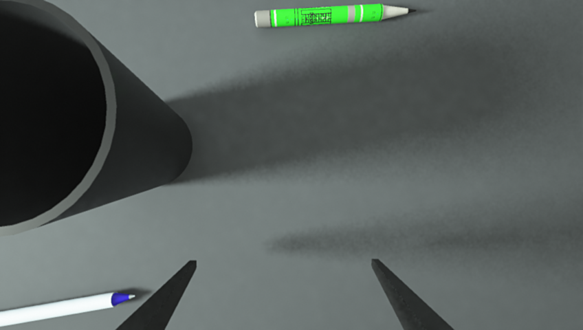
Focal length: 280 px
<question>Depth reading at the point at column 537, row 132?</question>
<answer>18.7 centimetres</answer>
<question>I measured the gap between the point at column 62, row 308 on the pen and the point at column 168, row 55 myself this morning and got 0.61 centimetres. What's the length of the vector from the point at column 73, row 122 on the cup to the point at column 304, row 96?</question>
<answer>13.6 centimetres</answer>
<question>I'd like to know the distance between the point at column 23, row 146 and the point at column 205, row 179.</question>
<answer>9 centimetres</answer>
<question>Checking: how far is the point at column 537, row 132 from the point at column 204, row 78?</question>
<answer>22.7 centimetres</answer>
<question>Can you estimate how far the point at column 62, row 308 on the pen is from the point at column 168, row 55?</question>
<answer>It looks closer to 17.6 centimetres, so I'd double-check that 0.61 centimetres.</answer>
